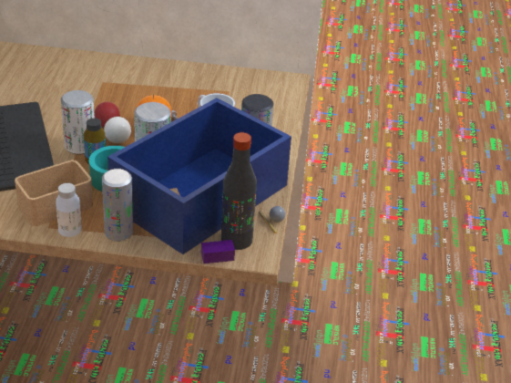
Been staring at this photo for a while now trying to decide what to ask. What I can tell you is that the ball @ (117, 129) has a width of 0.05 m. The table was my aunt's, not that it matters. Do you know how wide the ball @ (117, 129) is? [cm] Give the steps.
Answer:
Actual size = 5.0 cm (given)
So the width is 5.0 cm.
